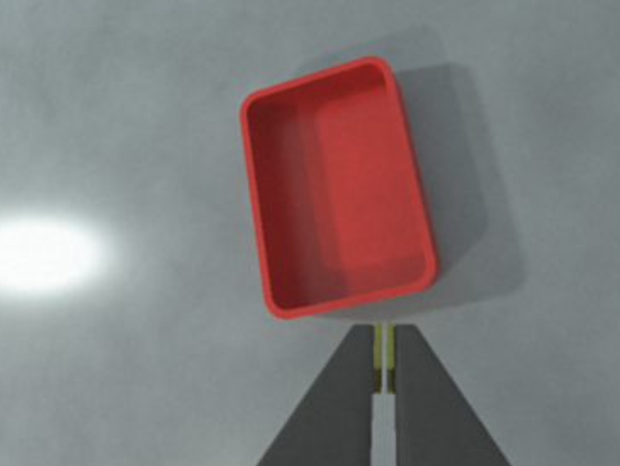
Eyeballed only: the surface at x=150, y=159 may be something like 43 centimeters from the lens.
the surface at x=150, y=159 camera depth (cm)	28.8
